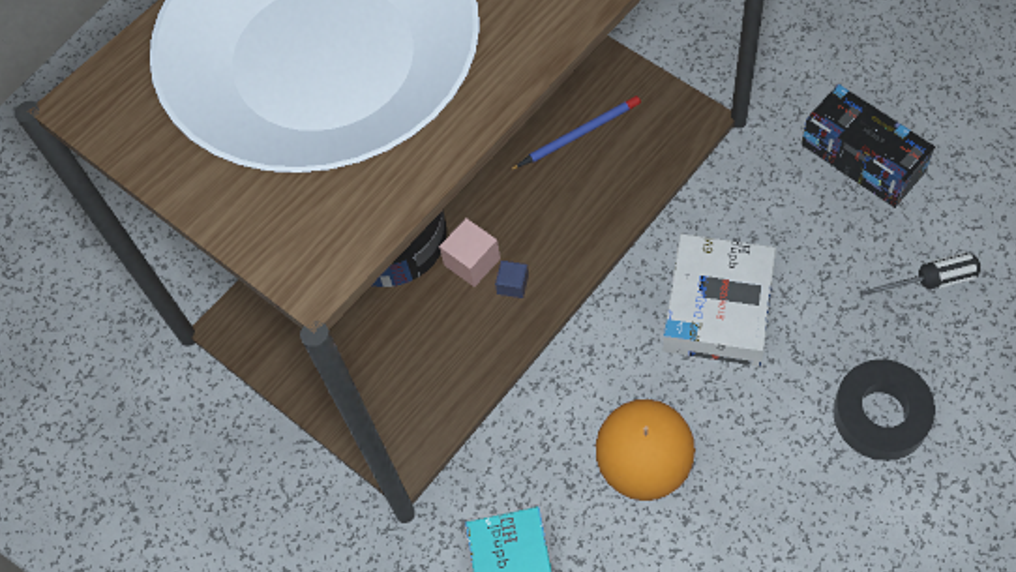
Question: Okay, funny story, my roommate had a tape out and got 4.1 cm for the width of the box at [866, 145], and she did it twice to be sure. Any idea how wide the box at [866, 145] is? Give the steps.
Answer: Physical size = 4.1 cm (from the question)
No estimate is needed, so the answer is 4.1 cm.
